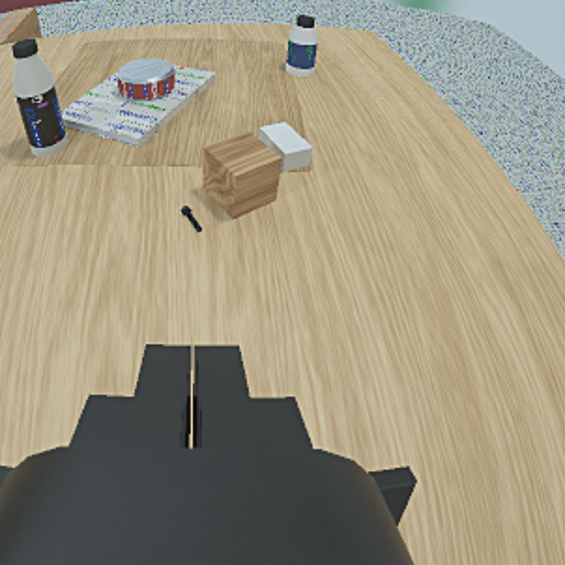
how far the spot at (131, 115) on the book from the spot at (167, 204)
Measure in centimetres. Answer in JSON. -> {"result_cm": 17.8}
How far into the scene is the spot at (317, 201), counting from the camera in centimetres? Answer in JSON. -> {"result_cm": 46.9}
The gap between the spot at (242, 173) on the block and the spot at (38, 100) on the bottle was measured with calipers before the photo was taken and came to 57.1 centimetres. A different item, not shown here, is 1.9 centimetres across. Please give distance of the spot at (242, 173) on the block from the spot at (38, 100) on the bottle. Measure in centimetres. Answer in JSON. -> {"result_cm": 57.1}
